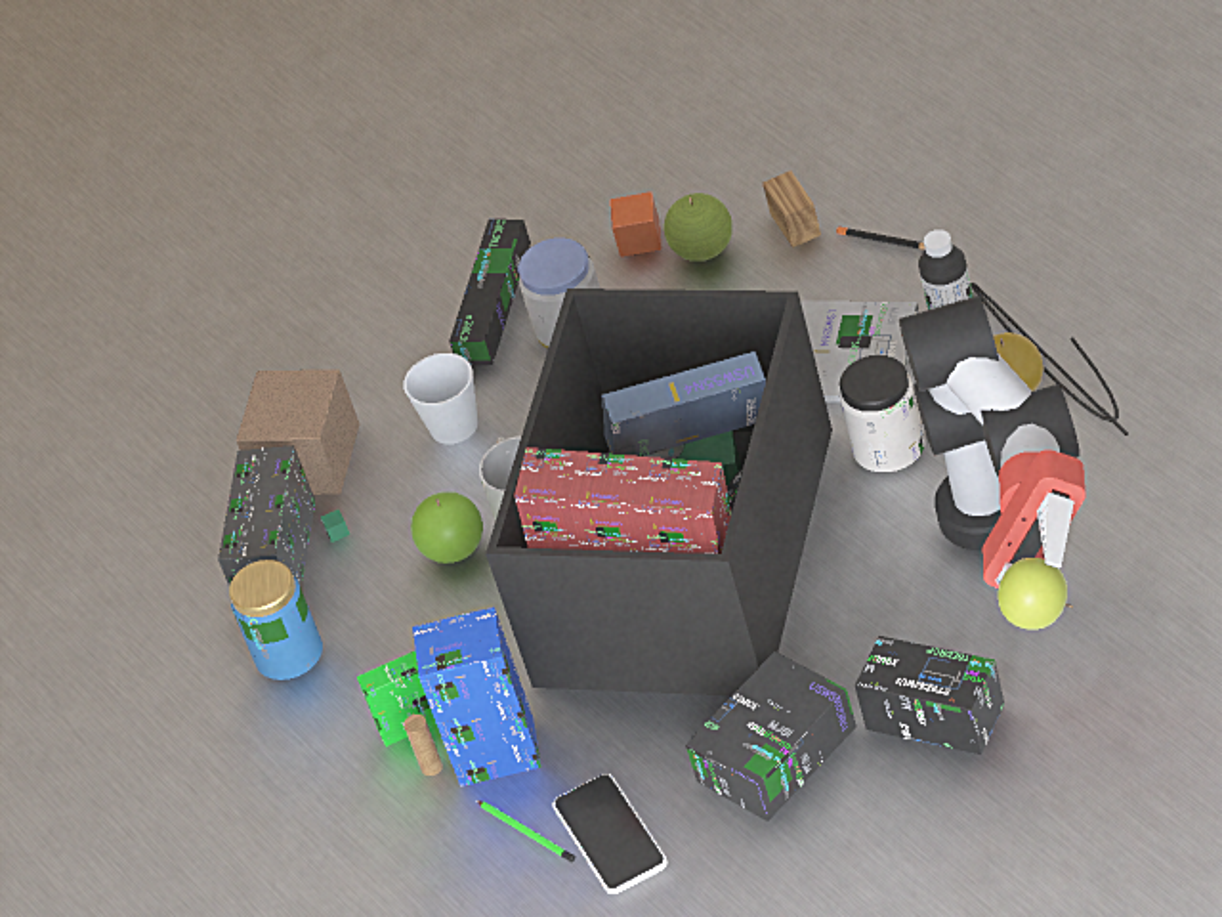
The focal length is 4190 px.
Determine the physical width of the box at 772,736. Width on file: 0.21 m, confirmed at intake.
0.21 m

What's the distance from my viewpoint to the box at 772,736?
about 5.64 m

